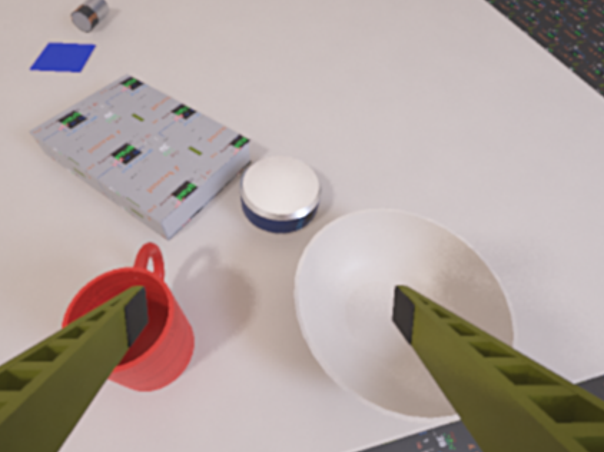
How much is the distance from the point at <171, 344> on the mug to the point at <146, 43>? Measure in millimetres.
roughly 506 millimeters
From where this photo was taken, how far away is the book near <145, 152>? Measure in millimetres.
roughly 347 millimeters
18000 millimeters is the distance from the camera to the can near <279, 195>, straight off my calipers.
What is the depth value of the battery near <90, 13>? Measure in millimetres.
roughly 506 millimeters
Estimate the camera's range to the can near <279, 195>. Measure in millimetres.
I think there's been a mix-up: it looks like 334 millimeters, not 18000 millimeters.
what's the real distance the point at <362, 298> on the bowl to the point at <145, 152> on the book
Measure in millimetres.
roughly 269 millimeters
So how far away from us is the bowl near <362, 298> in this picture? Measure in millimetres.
roughly 318 millimeters
